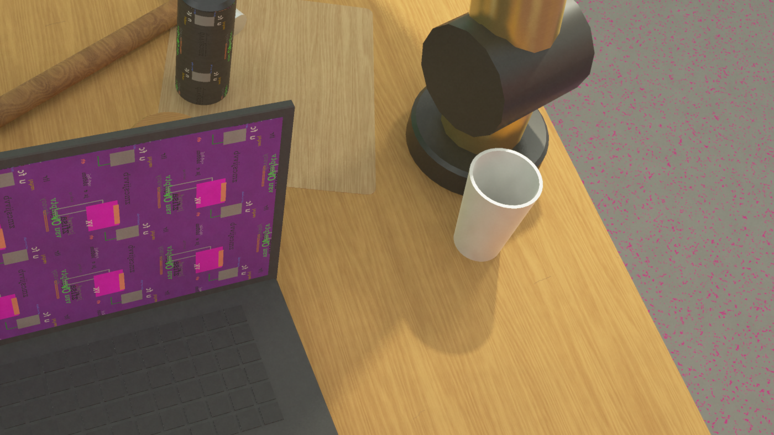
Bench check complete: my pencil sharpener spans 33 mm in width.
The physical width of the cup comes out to 59 mm.
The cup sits 903 mm from the camera.
